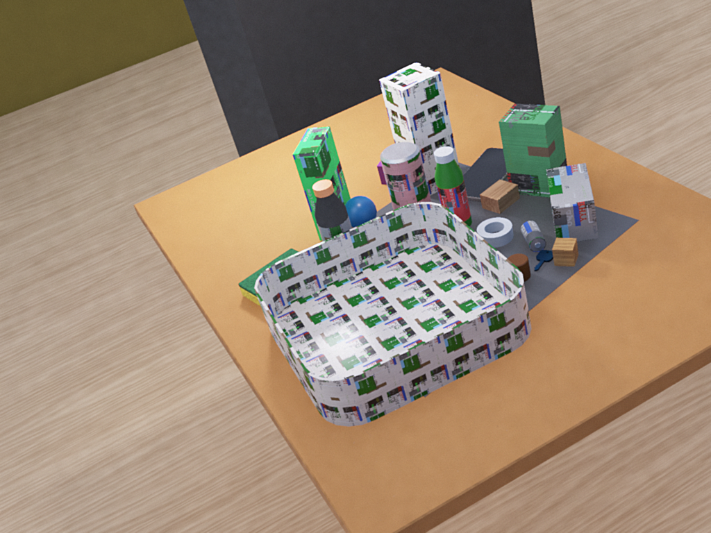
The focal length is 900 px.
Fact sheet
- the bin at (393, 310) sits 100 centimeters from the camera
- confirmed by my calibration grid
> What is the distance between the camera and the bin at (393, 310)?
100 centimeters
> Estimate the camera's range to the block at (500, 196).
110 centimeters
